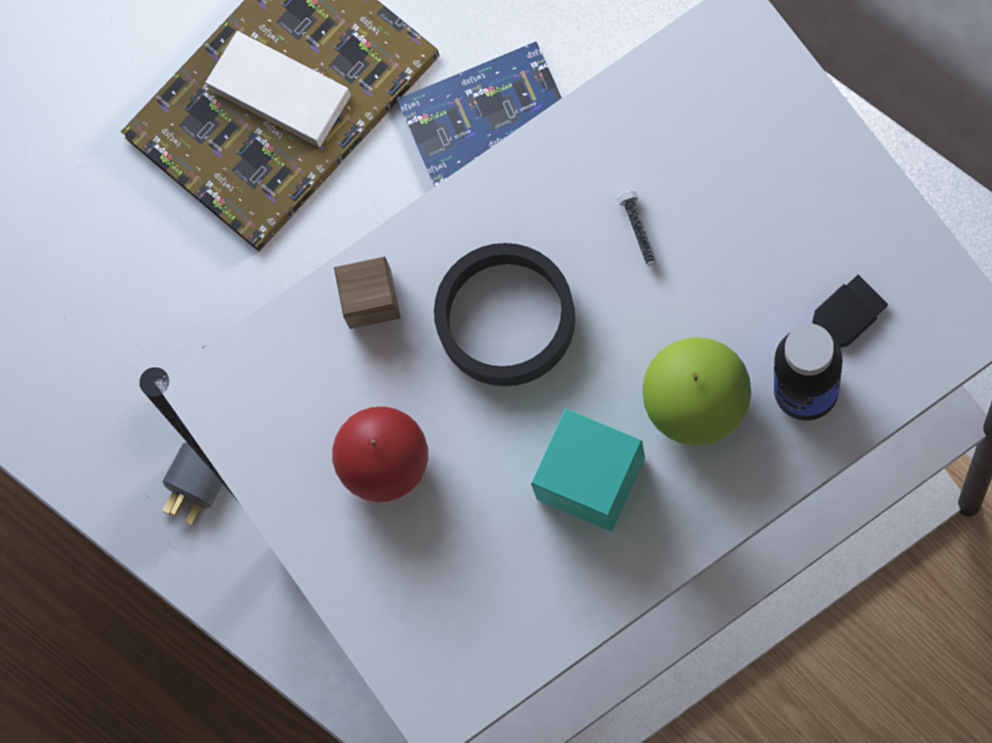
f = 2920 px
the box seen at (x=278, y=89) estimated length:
0.4 feet
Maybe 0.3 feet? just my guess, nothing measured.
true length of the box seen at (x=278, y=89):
0.4 feet
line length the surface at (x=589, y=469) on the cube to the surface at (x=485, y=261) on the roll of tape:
0.6 feet
